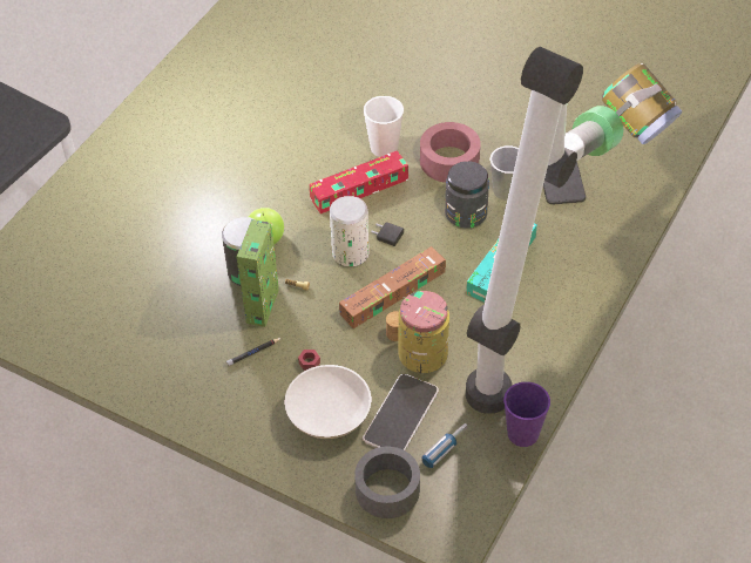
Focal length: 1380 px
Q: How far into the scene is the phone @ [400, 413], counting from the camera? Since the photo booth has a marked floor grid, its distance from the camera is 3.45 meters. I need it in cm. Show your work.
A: Distance from the camera = 345.0 cm (given)
No estimate is needed, so the answer is 345.0 cm.
